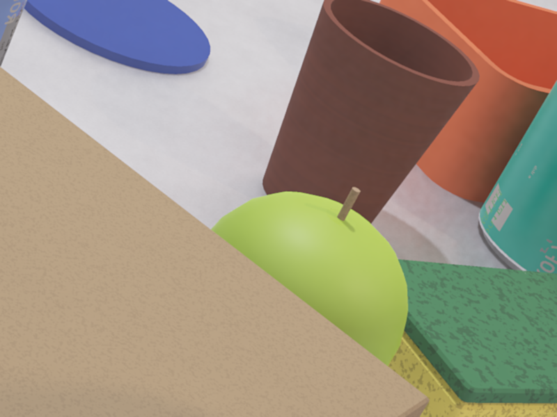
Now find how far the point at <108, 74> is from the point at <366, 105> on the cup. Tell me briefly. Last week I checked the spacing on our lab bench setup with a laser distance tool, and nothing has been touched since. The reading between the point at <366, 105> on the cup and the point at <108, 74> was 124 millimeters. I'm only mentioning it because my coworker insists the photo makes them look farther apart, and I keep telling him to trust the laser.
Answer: Straight line: 124 millimeters.
